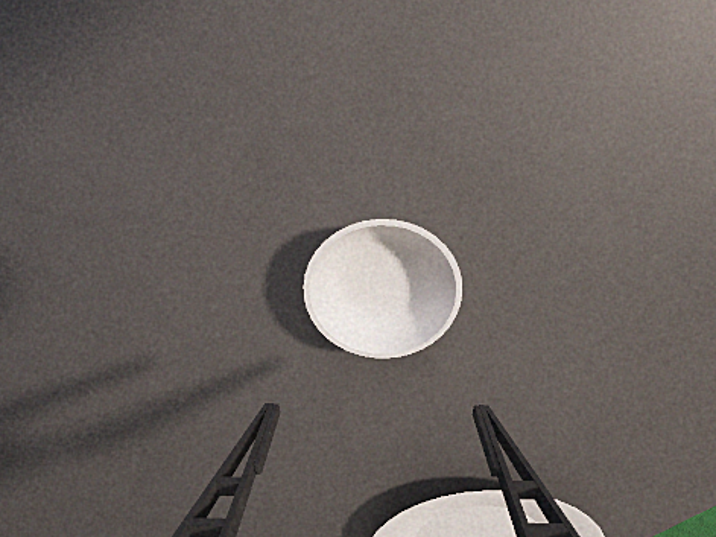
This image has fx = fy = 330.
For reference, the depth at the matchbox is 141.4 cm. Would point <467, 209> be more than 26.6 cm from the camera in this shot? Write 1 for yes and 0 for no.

0

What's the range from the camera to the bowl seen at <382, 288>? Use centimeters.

Approximately 18.9 cm.

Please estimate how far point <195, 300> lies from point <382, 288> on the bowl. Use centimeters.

I'd say 11.4 cm.

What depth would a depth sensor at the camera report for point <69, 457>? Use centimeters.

27.7 cm from the camera.

